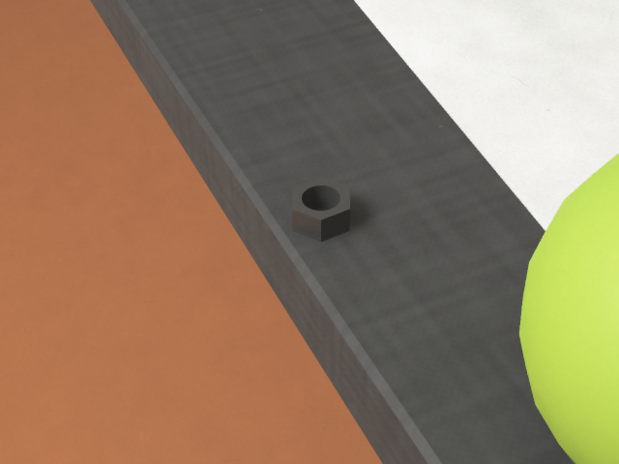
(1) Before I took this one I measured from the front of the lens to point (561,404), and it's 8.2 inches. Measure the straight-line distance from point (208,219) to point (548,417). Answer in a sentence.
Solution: Between point (208,219) and point (548,417), the distance is 59.7 inches.
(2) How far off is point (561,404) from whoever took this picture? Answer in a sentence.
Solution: Point (561,404) has a depth from the camera of 8.2 inches.
